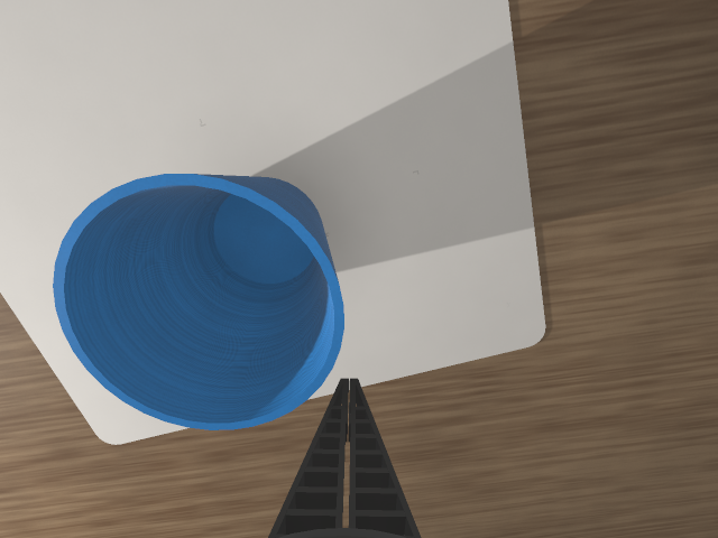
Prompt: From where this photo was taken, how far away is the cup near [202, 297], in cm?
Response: 17.5 centimeters

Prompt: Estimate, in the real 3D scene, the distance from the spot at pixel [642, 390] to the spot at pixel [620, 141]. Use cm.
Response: 16 centimeters

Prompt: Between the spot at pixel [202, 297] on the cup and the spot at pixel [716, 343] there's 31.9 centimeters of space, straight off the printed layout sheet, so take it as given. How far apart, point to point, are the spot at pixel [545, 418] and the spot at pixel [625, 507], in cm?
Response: 11.9 centimeters

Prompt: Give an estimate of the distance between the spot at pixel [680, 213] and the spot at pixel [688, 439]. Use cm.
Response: 17.7 centimeters

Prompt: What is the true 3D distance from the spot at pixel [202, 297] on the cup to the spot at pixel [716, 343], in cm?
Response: 31.9 centimeters

